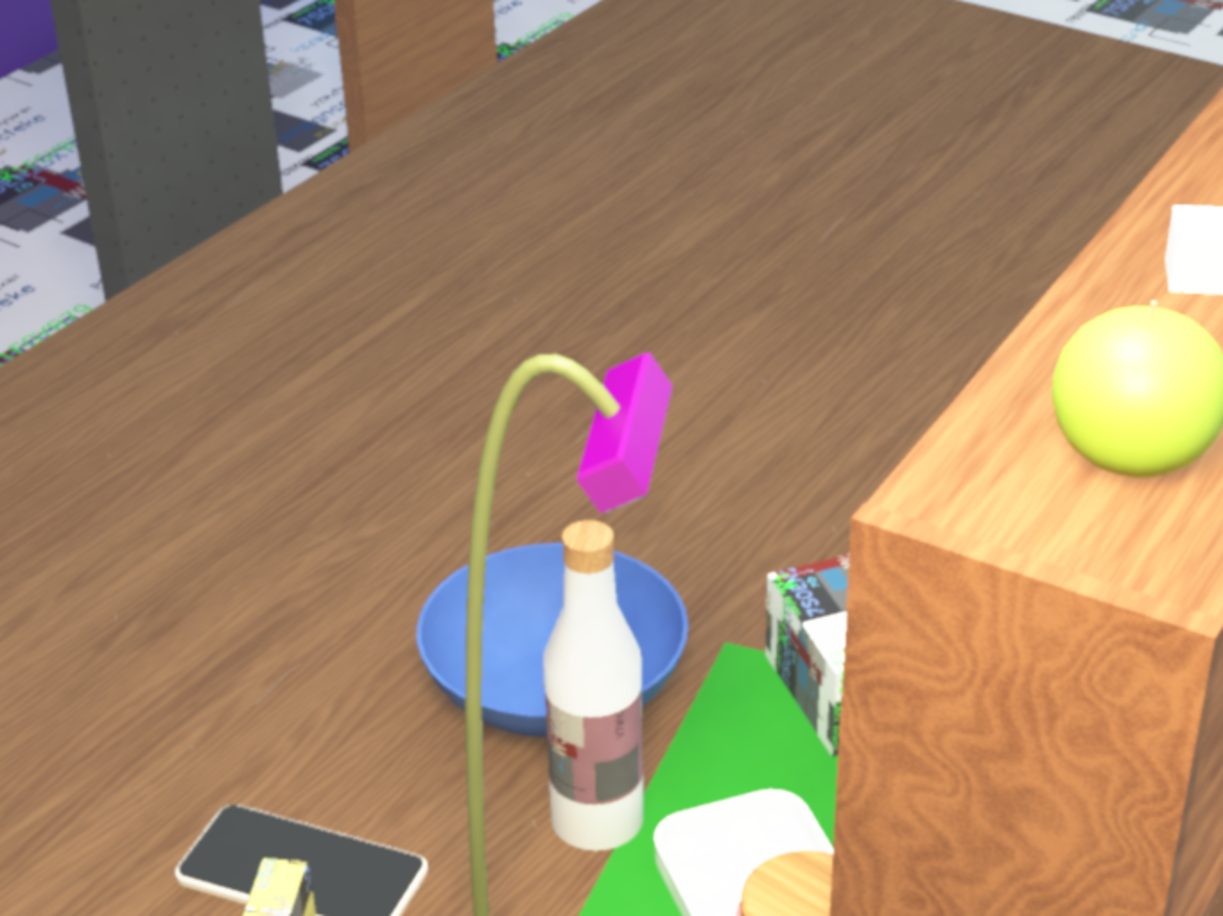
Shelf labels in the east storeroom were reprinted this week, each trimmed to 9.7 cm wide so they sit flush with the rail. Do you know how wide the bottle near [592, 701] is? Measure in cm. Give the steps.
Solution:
Distance from the camera ≈ 136.3 cm
Opposite edges: (546, 687), (639, 682)
Apparent span = sqrt((639 - 546)^2 + (687 - 682)^2) = 93 px
Focal length ≈ 2230 px
True span = distance from the camera * apparent span / focal length = 136.3 * 93 / 2230 = 5.7 cm
